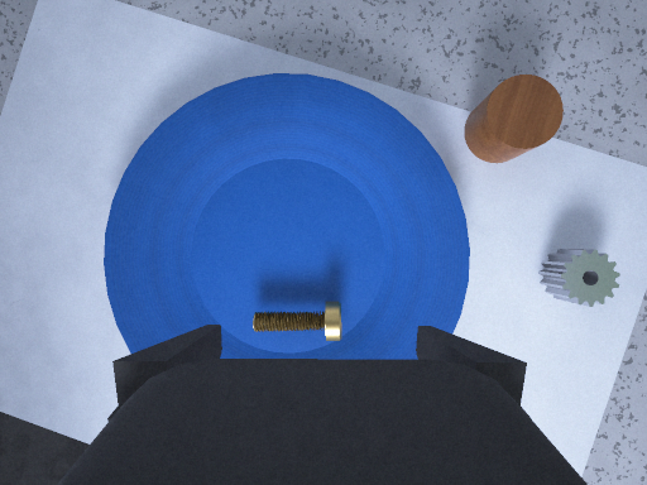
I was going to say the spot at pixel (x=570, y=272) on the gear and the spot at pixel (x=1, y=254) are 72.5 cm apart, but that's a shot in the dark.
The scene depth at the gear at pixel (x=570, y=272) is 18.8 cm.
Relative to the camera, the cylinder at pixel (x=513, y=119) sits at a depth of 17.9 cm.
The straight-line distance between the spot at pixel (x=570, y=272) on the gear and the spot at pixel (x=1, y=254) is 34.9 cm.
